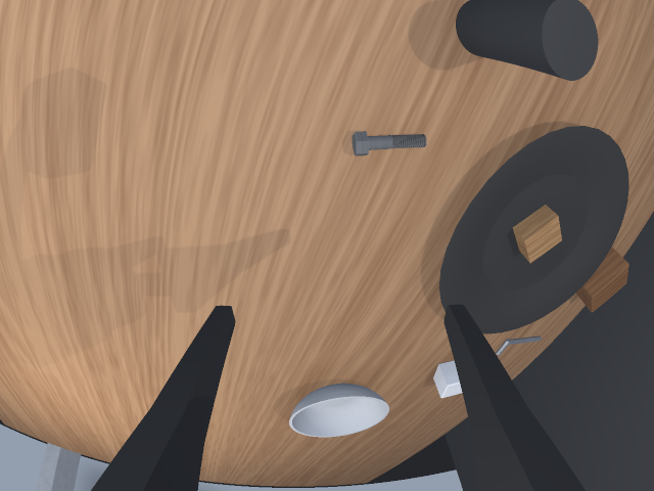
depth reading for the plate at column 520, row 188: 20 centimeters
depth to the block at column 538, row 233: 21 centimeters
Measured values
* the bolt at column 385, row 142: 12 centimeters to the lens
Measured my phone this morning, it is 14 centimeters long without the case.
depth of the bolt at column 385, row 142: 12 centimeters
